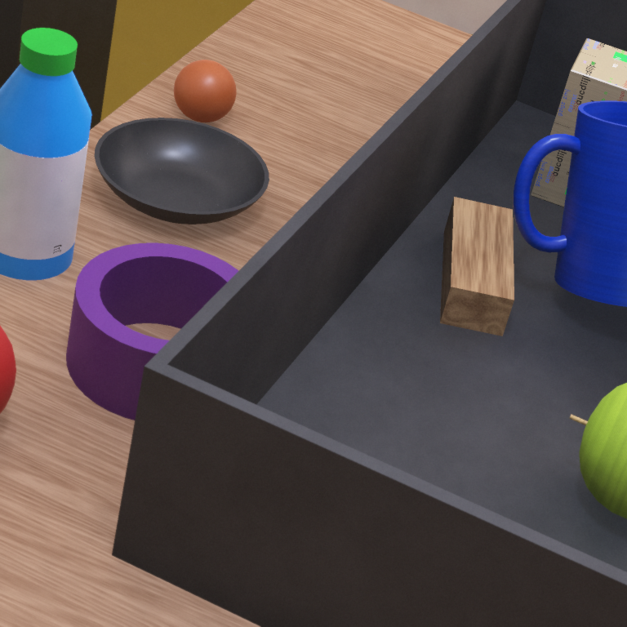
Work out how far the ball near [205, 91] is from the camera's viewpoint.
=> 45 inches.
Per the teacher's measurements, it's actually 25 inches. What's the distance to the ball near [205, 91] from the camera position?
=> 25 inches from the camera.
